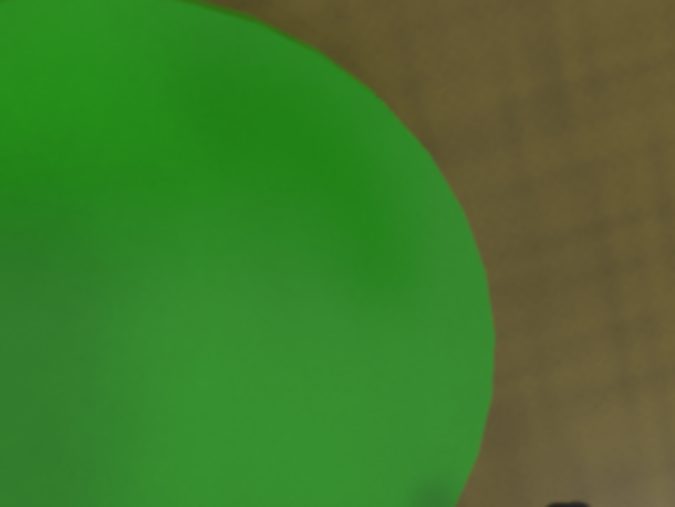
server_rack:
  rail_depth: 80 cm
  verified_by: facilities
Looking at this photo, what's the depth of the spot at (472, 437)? 15.3 cm
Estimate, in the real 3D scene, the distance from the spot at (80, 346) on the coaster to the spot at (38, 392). 0.8 cm
